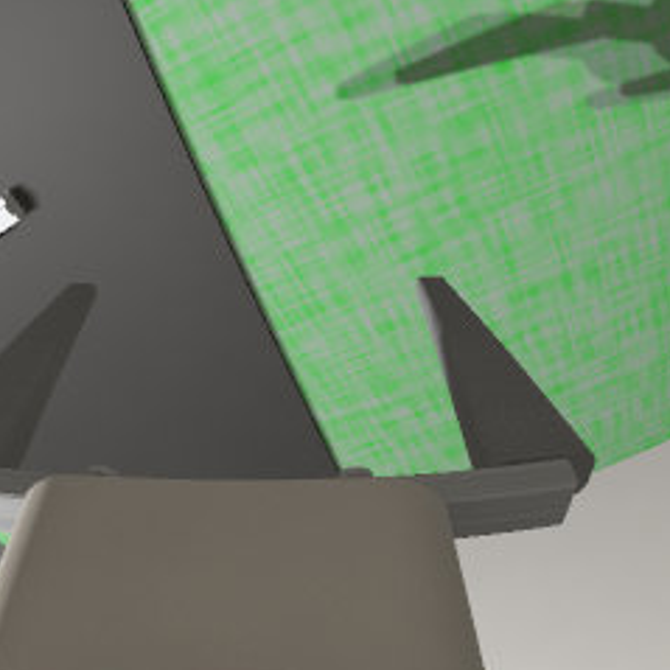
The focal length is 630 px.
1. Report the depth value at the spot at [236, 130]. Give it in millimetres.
214 mm
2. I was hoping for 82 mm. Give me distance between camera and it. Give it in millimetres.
214 mm
